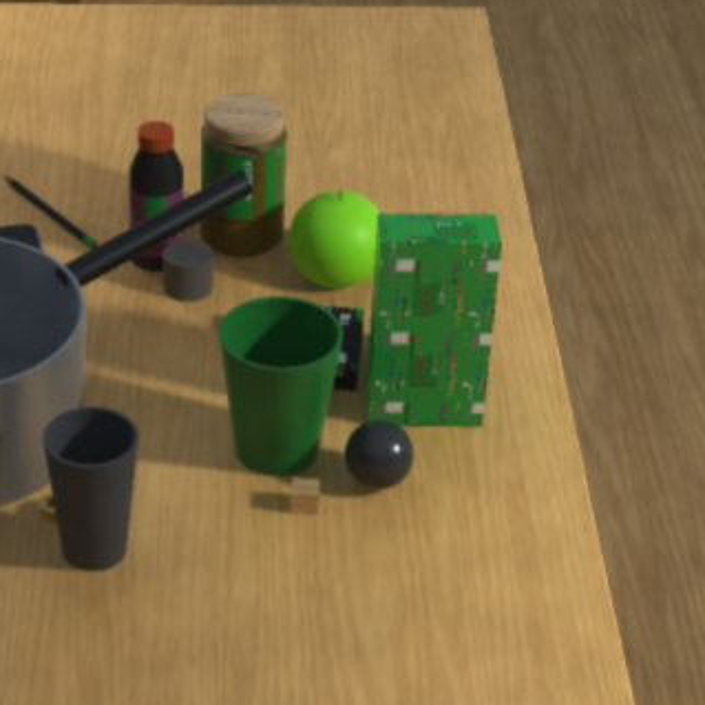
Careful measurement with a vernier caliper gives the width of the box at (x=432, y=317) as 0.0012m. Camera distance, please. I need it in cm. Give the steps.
0.0012m can't be right, so I'll go by the picture.
Real size: about 8.9 cm
Endpoints: (373, 315), (492, 323)
Apparent size = sqrt((492 - 373)^2 + (323 - 315)^2) = 119 px
Focal length: about 2070 px
Depth = focal length * real size / apparent size = 2070 * 8.9 / 119 = 154.8 cm
